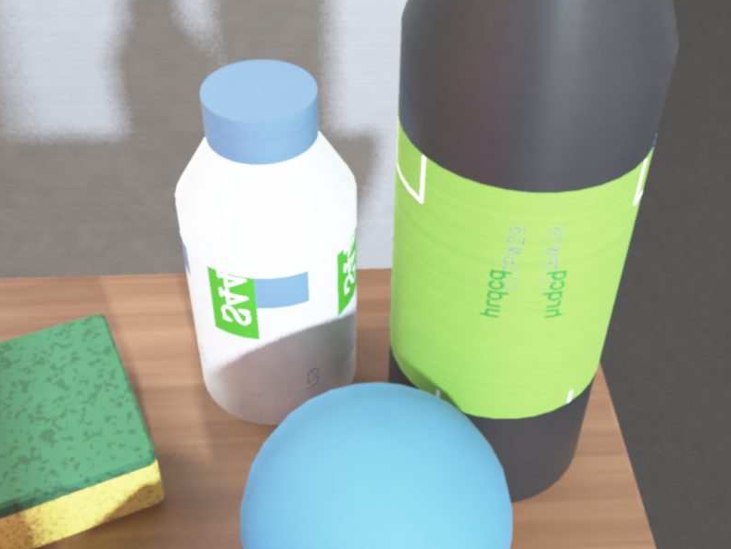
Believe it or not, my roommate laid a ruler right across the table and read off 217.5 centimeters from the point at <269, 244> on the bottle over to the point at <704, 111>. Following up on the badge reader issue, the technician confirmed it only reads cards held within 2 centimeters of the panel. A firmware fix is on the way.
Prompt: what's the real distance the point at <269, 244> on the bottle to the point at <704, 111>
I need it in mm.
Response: From what you told me, 2175 mm.

